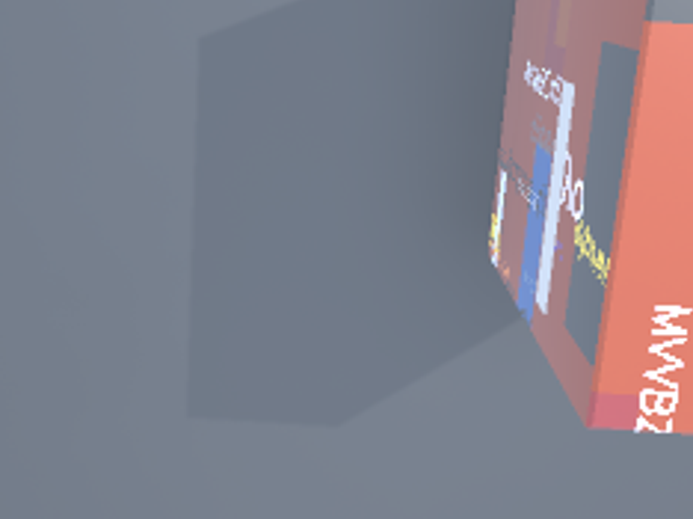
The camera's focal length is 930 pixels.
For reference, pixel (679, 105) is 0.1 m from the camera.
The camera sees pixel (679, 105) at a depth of 0.1 m.
